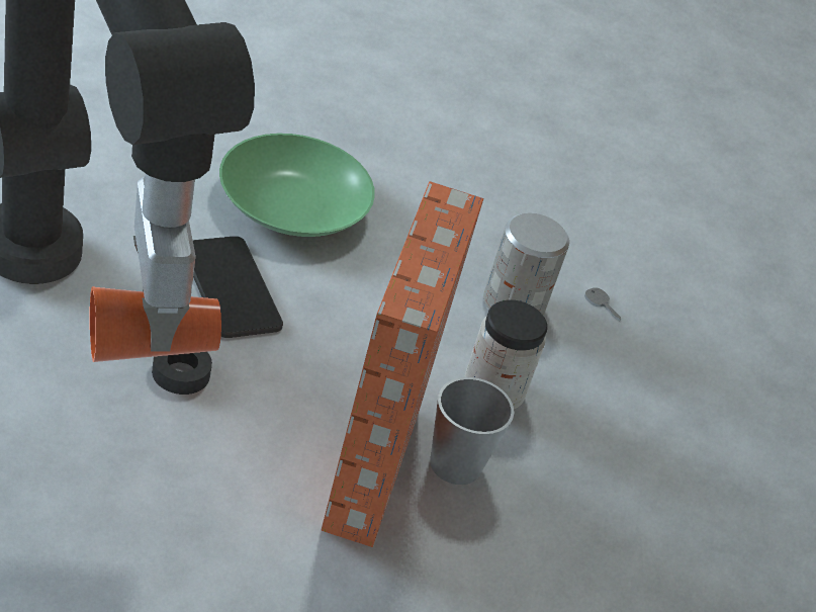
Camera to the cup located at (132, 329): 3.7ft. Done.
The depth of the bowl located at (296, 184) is 5.2ft.
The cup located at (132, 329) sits 3.7ft from the camera.
